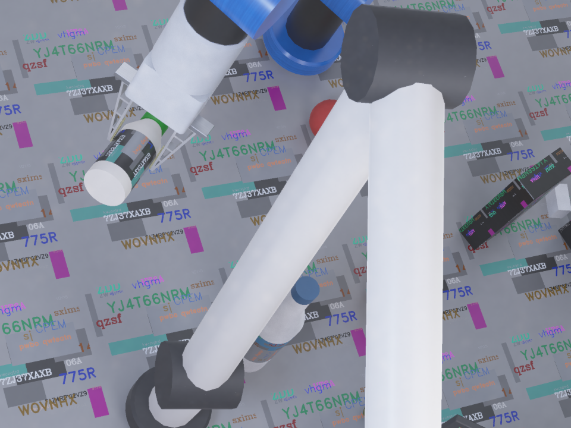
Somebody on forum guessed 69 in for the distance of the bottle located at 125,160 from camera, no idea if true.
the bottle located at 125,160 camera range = 60.2 in
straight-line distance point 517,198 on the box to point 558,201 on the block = 7.8 in
